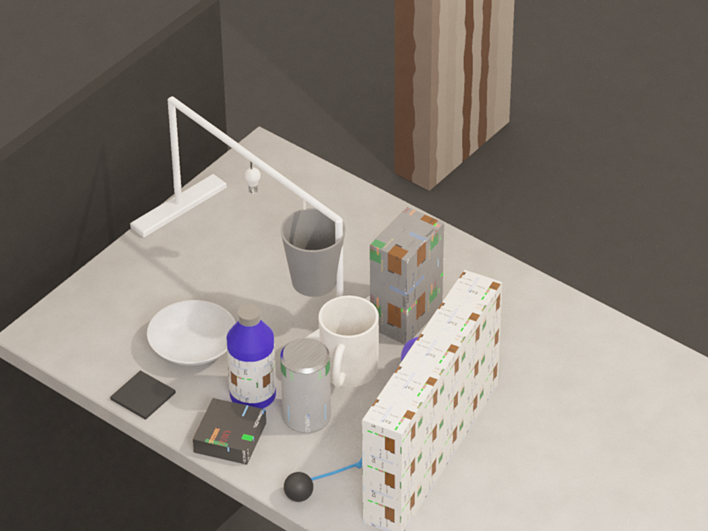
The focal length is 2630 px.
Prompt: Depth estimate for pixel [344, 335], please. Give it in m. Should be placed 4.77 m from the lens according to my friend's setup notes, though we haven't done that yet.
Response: About 3.65 m.

